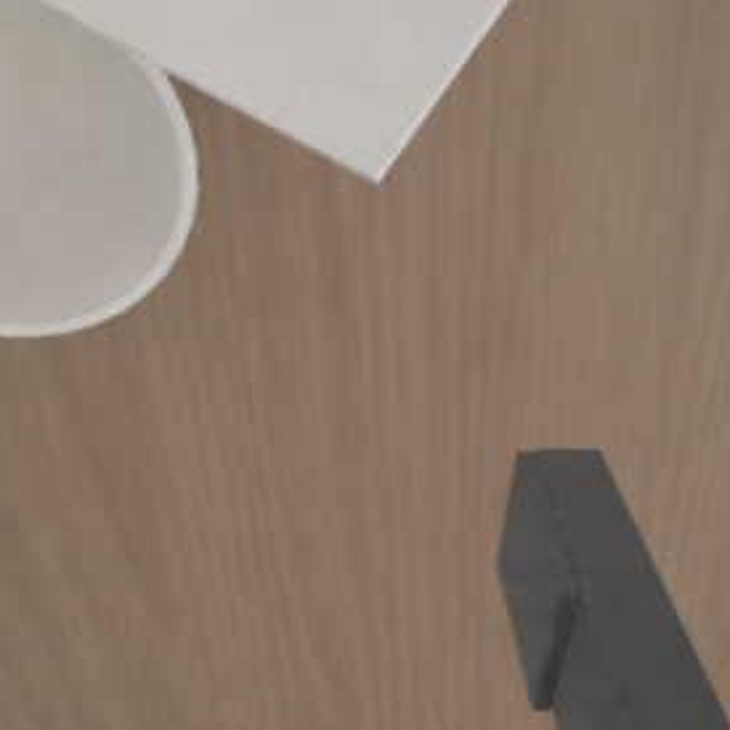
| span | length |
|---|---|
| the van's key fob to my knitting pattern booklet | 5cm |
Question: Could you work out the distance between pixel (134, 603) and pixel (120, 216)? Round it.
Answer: 16cm

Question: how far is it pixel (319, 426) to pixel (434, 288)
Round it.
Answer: 6cm

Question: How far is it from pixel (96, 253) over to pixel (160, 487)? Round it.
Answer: 10cm

